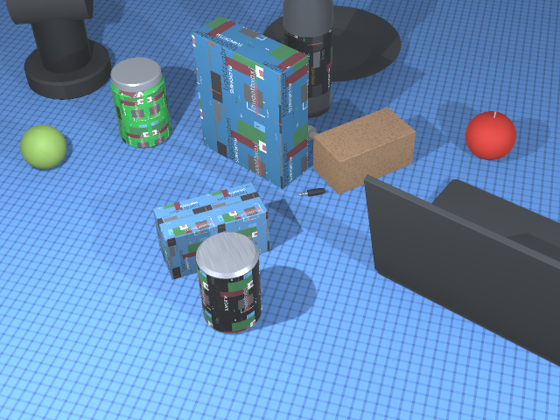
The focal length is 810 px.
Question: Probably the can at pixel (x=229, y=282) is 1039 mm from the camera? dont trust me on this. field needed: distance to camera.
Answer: approximately 924 mm

